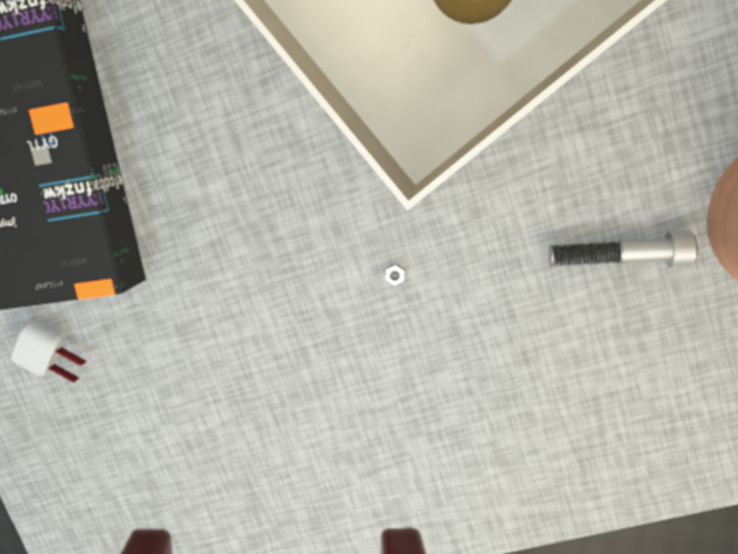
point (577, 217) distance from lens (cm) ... 36.5
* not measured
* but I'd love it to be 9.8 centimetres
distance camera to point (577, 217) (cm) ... 36.5
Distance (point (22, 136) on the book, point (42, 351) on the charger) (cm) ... 12.8
